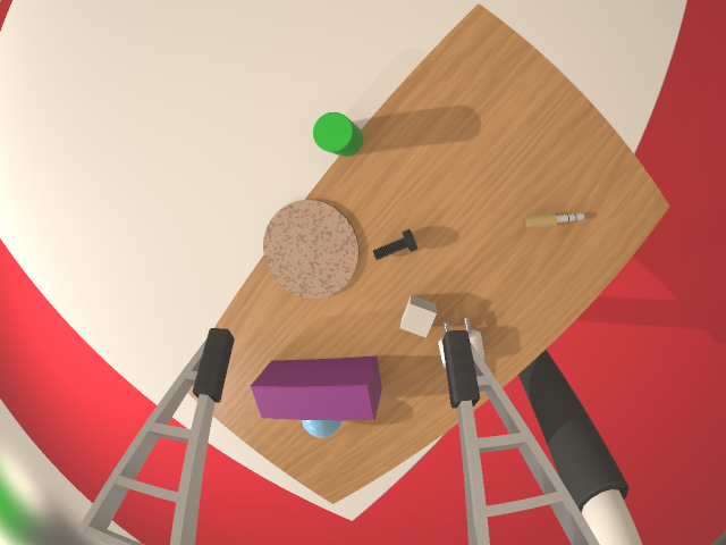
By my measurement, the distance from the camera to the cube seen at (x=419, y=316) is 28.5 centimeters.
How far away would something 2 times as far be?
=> 57 centimeters.
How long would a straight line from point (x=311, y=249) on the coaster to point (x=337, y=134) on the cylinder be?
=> 11.1 centimeters.
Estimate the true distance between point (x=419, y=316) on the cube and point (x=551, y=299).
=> 12.9 centimeters.
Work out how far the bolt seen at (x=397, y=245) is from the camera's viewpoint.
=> 28.4 centimeters.
